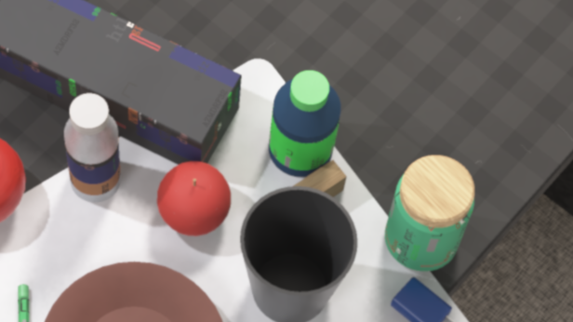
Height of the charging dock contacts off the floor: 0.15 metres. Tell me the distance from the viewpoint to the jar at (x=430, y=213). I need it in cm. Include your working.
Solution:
Actual size: about 6.0 cm
Opposite edges: (393, 199), (465, 227)
Size in pixels = sqrt((465 - 393)^2 + (227 - 199)^2) = 77 px
Focal length: about 1780 px
Depth = focal length * actual size / size in pixels = 1780 * 6.0 / 77 = 138.7 cm
